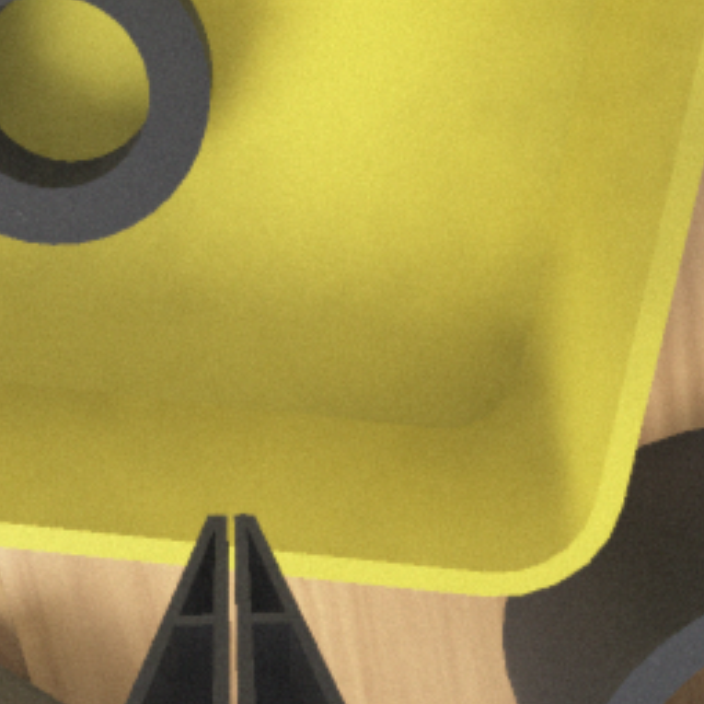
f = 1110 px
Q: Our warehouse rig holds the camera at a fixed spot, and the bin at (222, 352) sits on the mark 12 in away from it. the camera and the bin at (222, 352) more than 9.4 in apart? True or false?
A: True.
